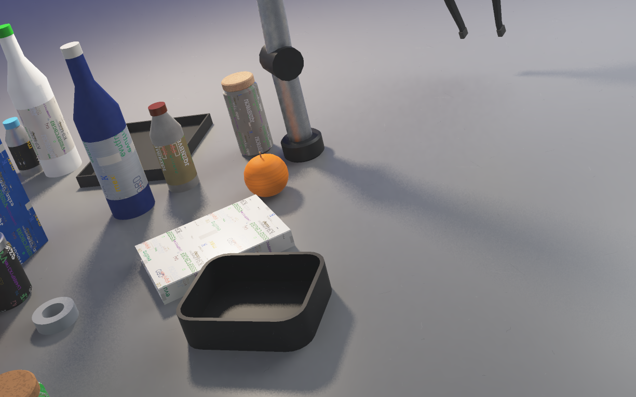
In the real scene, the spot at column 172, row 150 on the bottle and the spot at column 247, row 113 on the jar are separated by 151 mm, point to point.
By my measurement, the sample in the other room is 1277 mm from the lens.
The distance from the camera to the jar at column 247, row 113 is 1347 mm.
